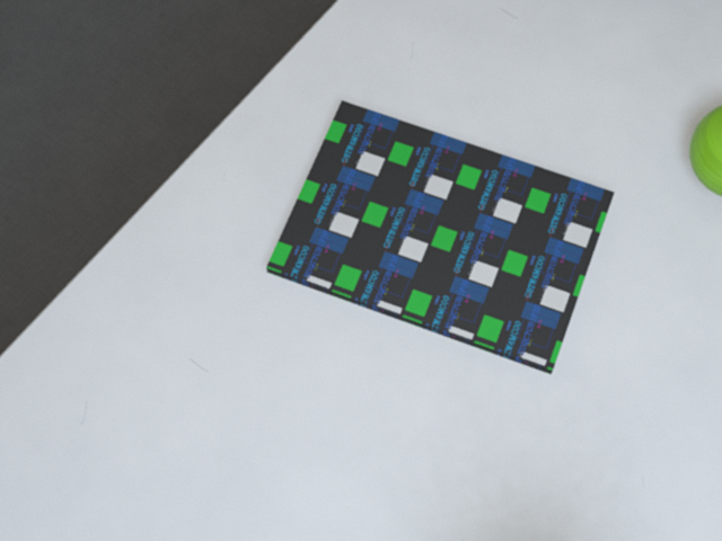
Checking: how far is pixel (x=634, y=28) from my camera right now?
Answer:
1006 mm
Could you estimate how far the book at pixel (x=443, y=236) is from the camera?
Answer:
926 mm
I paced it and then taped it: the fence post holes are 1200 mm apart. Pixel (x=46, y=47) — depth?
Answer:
1735 mm
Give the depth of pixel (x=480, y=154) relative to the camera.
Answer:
951 mm
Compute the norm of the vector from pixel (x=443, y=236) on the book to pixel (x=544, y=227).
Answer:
73 mm
